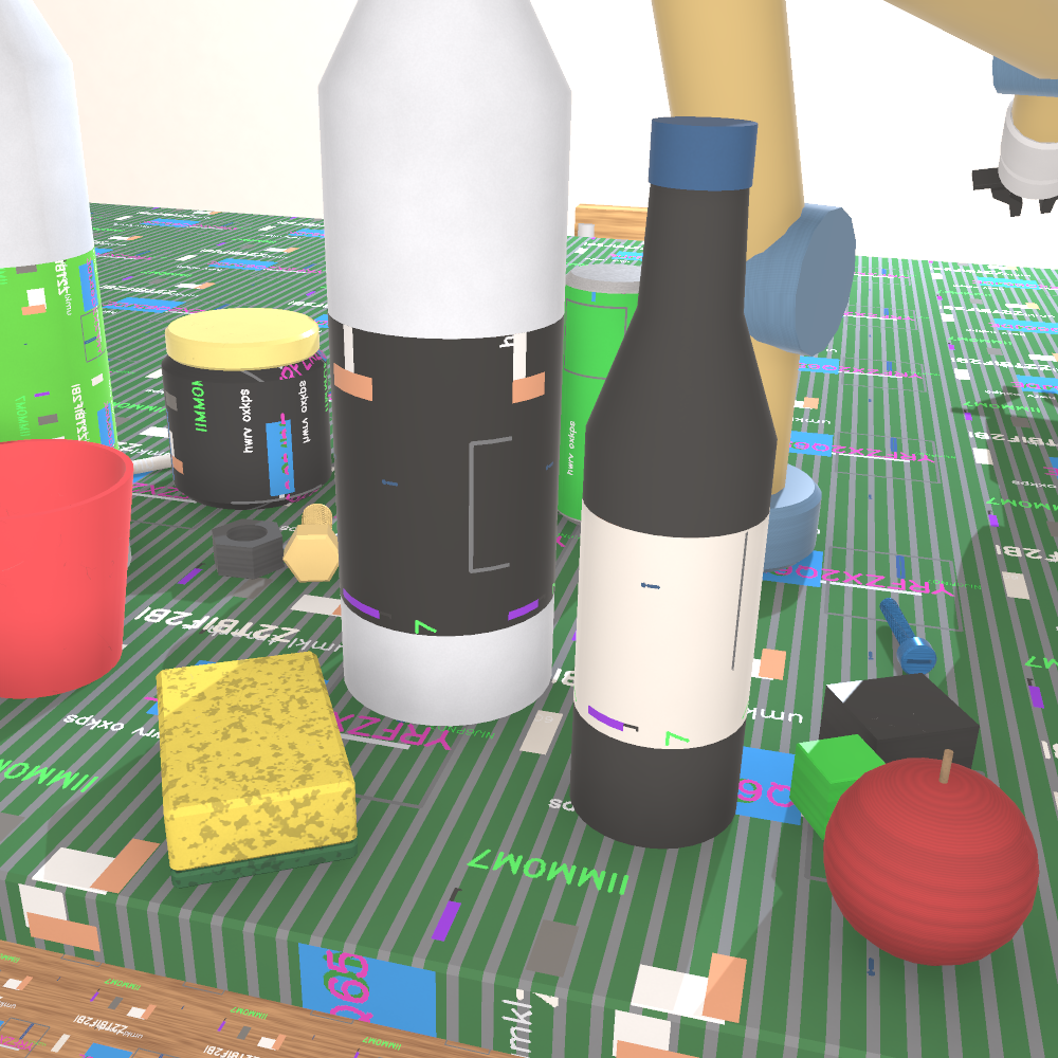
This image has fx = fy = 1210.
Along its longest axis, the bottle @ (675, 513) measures 233 mm.
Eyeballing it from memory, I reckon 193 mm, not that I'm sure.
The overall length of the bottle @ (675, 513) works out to 233 mm.
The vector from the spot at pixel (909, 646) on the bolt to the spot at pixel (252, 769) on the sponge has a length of 280 mm.
